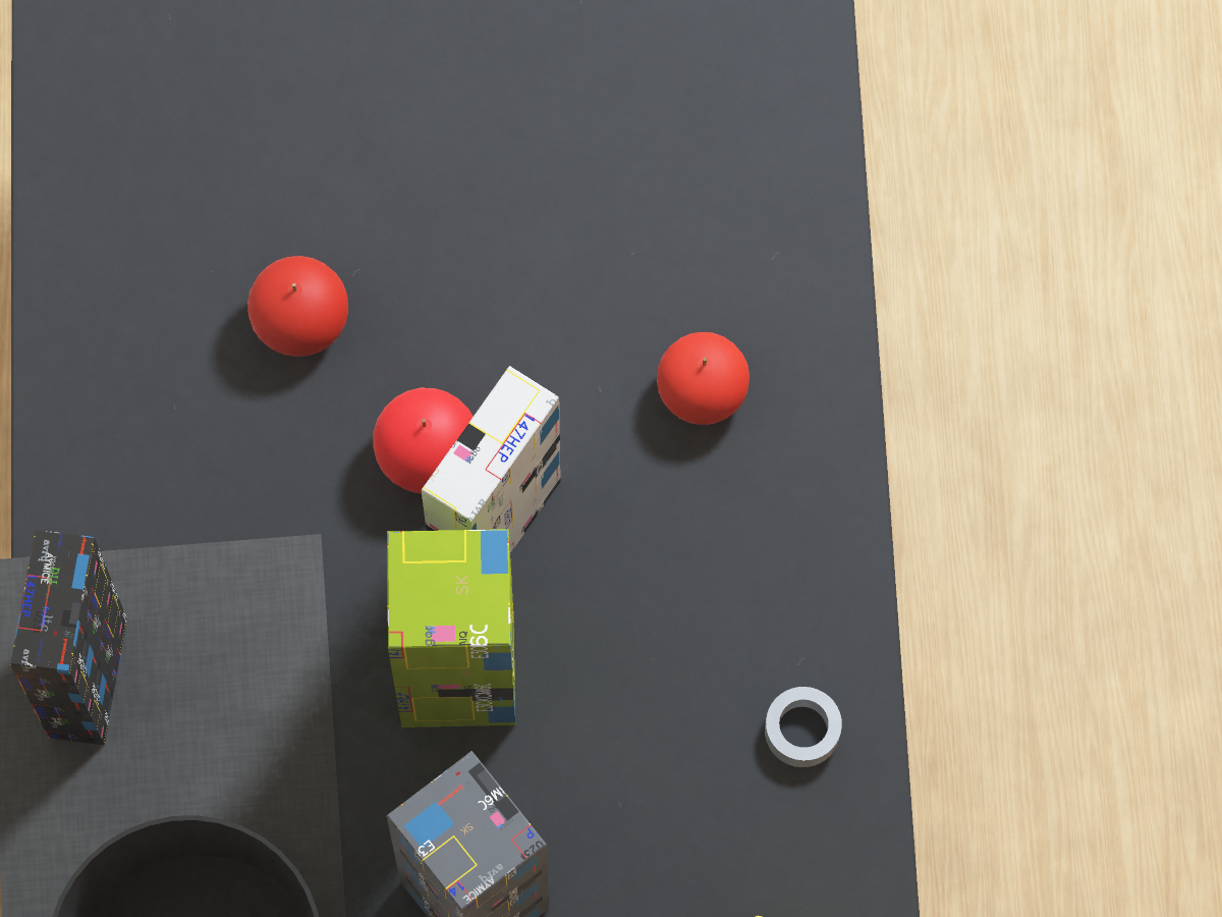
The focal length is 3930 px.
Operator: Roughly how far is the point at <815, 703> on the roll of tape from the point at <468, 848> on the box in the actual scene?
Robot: That's roughly 0.31 metres.
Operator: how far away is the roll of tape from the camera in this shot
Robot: Looks like 2.55 metres.
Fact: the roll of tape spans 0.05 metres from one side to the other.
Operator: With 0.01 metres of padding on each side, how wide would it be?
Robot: Going by the figure you gave, it's 0.07 metres.
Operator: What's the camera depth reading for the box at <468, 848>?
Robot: 2.4 metres from the camera.
